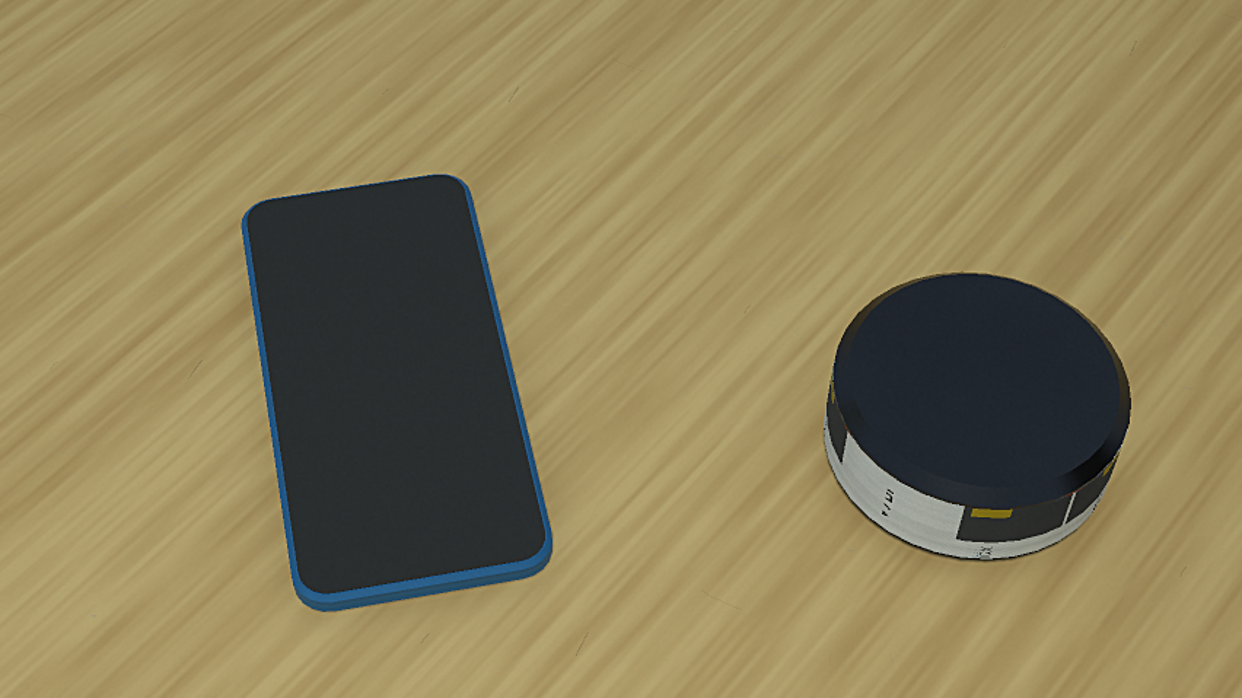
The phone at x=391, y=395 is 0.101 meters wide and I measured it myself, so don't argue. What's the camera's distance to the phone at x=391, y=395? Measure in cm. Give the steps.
True size ~ 10.1 cm (your figure)
Edge pixels: (268, 410), (513, 370)
Apparent size = sqrt((513 - 268)**2 + (410 - 370)**2) = 248 px
Focal length ~ 2060 px
Distance = focal length * true size / apparent size = 2060 * 10.1 / 248 = 83.9 cm
